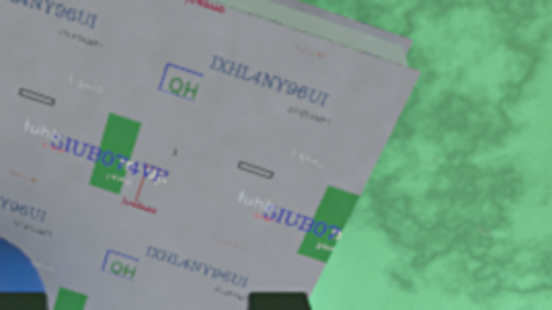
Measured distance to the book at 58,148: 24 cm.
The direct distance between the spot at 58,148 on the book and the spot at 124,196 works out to 2.3 cm.
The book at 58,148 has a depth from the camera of 24 cm.
